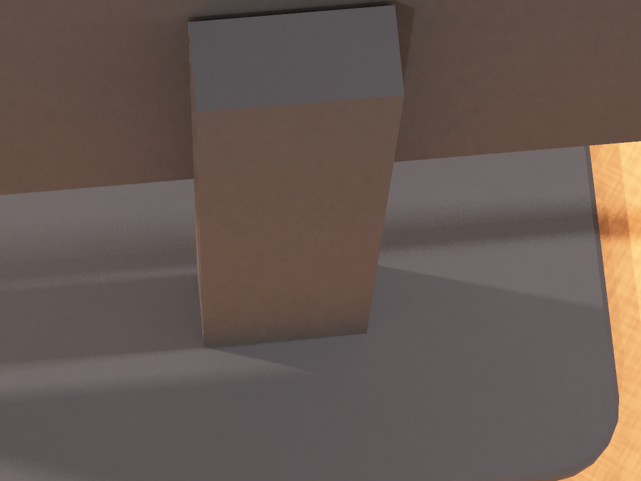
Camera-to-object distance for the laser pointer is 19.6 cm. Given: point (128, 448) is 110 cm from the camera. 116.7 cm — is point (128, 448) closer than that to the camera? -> Yes
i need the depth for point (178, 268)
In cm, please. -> About 111.5 cm
